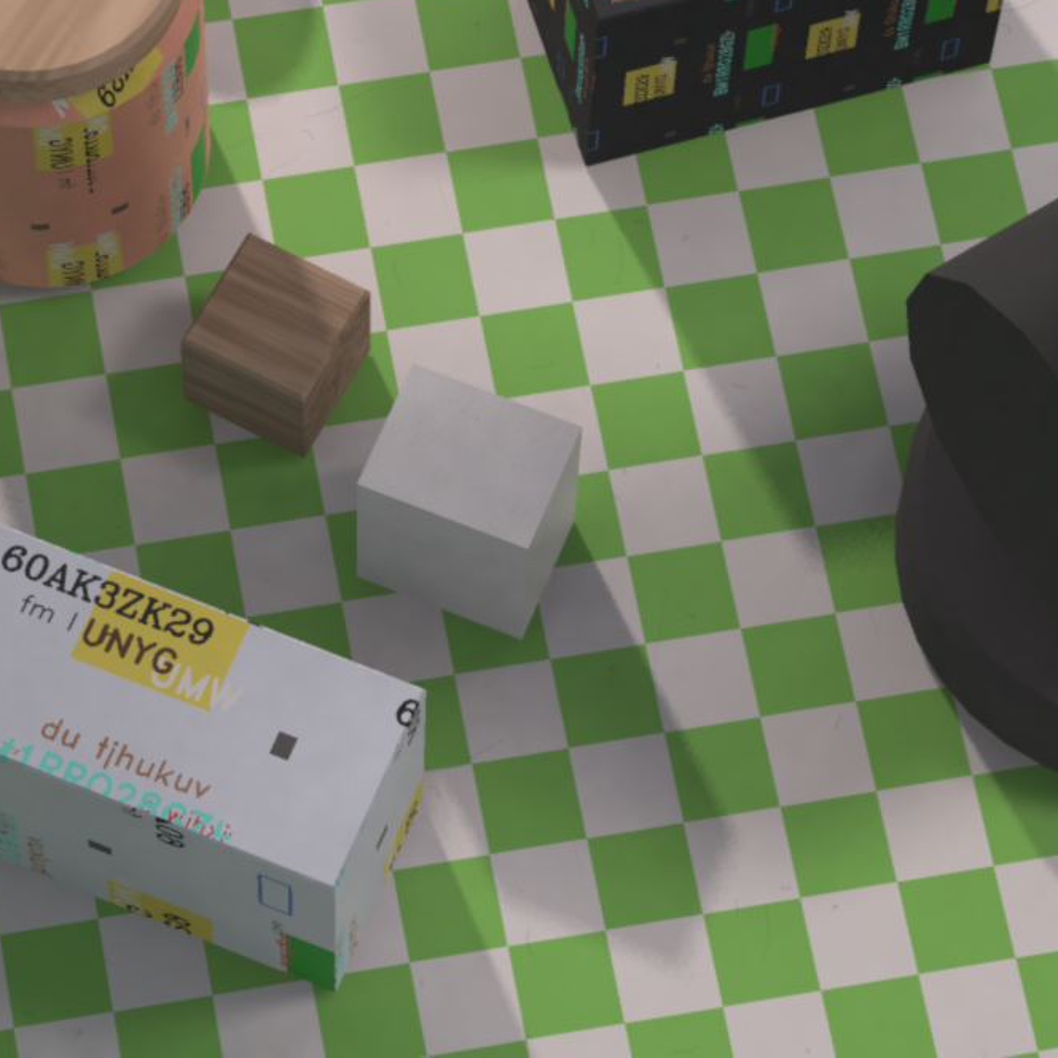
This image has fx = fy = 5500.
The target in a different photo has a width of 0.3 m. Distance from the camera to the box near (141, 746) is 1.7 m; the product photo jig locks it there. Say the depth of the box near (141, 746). The range from the camera to the box near (141, 746) is 1.7 m.
